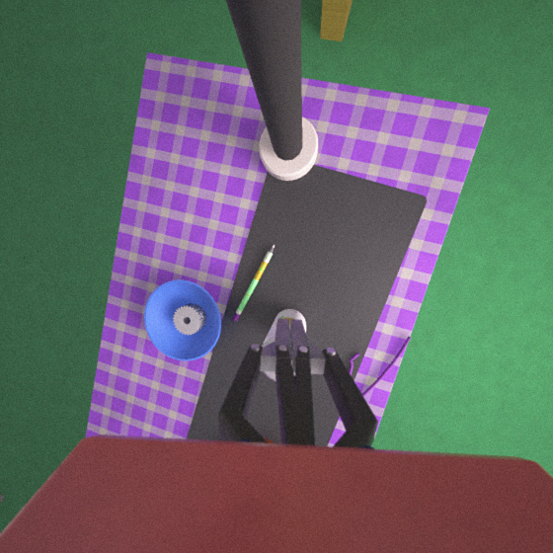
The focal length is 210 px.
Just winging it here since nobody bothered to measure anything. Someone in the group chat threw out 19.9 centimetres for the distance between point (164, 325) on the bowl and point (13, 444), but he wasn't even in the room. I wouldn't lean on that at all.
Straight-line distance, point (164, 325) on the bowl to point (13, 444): 209.9 centimetres.
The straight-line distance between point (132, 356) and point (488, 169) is 140 centimetres.
